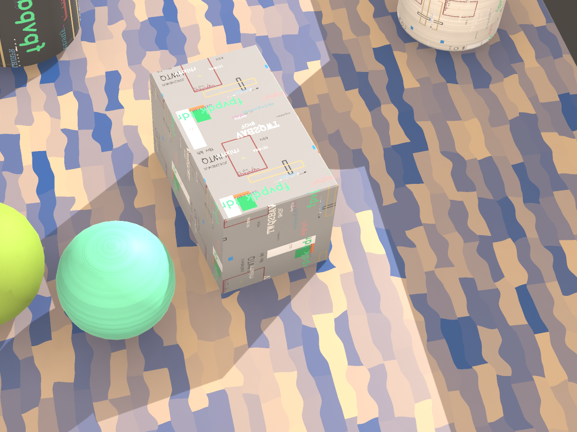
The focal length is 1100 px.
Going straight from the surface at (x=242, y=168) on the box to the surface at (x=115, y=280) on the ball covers 0.1m.
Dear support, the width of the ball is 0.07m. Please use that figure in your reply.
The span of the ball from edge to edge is 0.07m.
